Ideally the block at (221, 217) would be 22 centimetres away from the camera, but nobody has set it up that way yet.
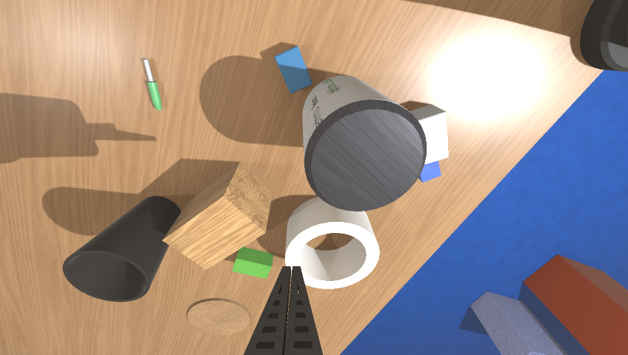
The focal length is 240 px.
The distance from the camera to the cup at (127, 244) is 20 centimetres.
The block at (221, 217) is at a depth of 21 centimetres.
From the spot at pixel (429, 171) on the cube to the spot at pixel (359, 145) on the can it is 15 centimetres.
